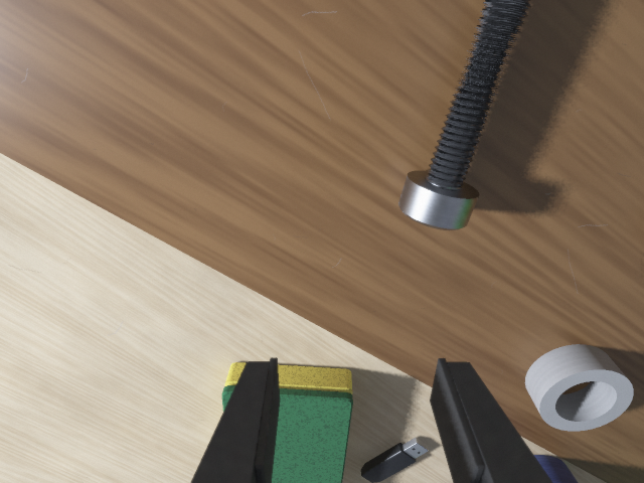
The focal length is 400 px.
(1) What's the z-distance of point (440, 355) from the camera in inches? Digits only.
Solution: 9.1
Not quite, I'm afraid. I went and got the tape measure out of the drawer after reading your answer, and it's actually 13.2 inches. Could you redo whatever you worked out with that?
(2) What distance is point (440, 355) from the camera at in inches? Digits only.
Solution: 13.2
